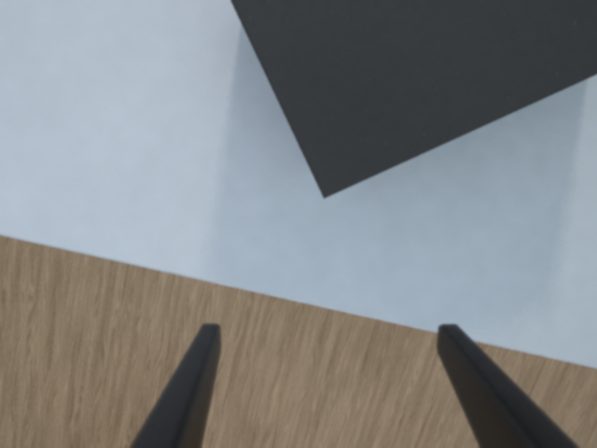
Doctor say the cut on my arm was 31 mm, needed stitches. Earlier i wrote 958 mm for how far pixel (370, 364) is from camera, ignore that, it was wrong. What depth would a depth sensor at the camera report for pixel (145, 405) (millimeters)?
1107
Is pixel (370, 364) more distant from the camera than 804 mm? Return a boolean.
true
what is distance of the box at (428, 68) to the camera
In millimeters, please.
201
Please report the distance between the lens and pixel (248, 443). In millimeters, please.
1136
